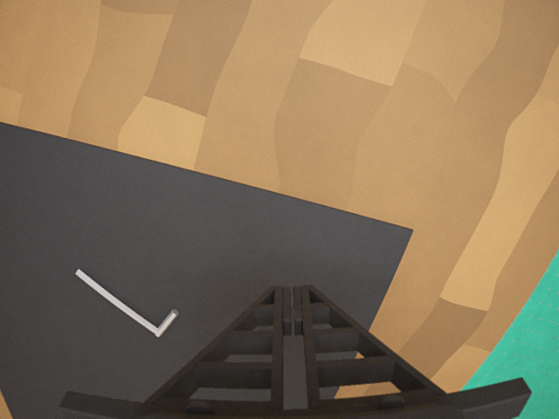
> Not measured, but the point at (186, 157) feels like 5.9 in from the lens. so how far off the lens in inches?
approximately 6.2 in
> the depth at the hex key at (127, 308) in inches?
approximately 7.2 in
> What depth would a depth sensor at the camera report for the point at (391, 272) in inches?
approximately 6.6 in
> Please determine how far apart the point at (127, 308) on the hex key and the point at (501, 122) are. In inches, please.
approximately 8.4 in
